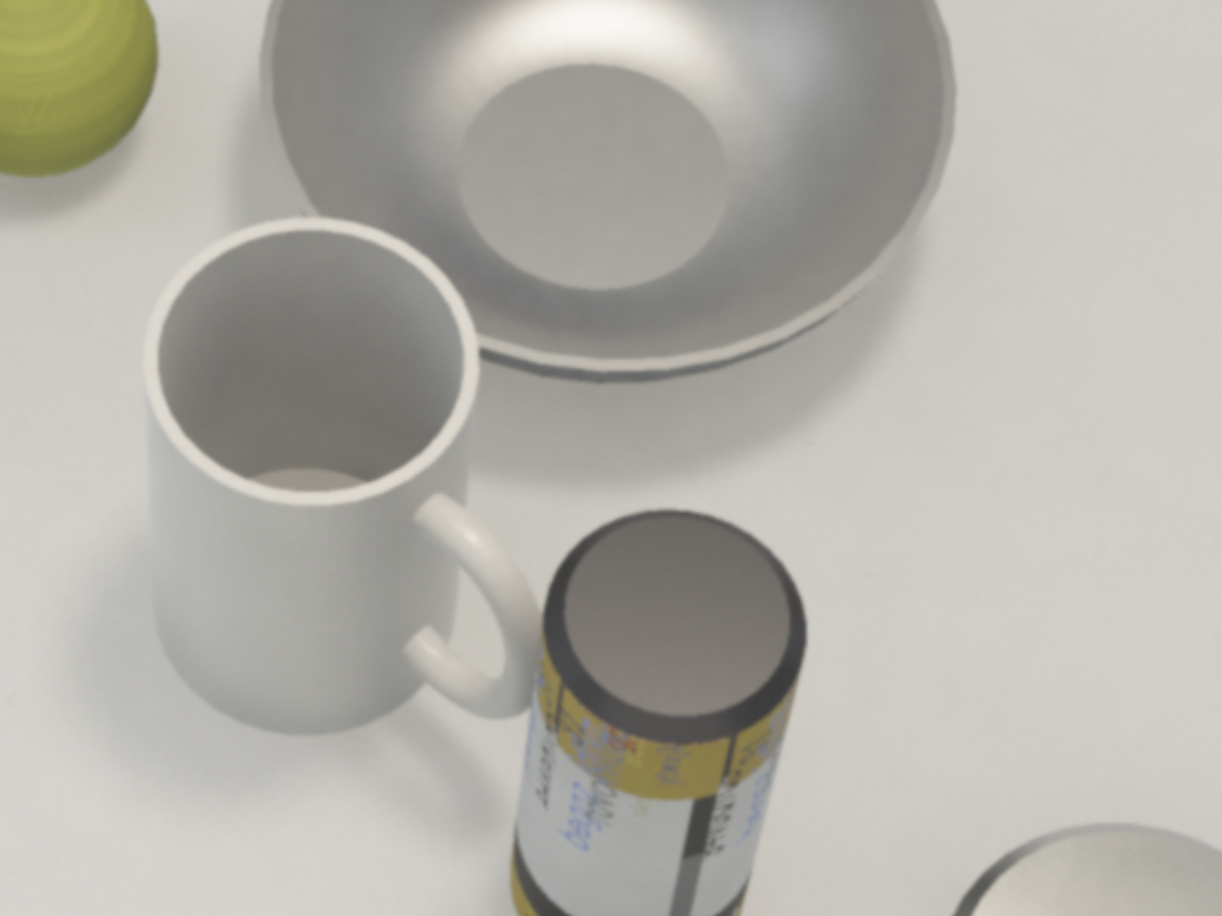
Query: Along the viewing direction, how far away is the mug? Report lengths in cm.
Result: around 98.9 cm
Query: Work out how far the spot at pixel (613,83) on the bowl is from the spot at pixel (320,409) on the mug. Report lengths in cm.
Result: around 13.9 cm
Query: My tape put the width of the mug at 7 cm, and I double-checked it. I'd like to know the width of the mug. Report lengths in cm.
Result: 7 cm
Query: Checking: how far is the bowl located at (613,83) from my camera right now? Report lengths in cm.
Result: around 106 cm
